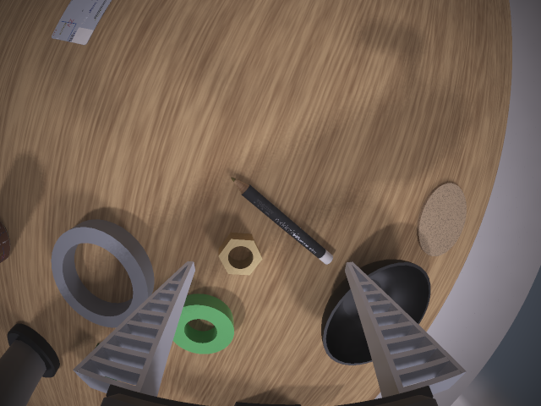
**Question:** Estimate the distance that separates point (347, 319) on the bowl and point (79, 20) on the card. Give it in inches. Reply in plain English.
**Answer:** The straight-line distance between point (347, 319) on the bowl and point (79, 20) on the card is 16.6 in.

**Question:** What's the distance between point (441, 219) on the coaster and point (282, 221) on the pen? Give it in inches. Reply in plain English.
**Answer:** From point (441, 219) on the coaster to point (282, 221) on the pen it is 7.8 in.

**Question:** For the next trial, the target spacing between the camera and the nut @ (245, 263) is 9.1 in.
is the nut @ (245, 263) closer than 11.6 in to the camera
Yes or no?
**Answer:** yes

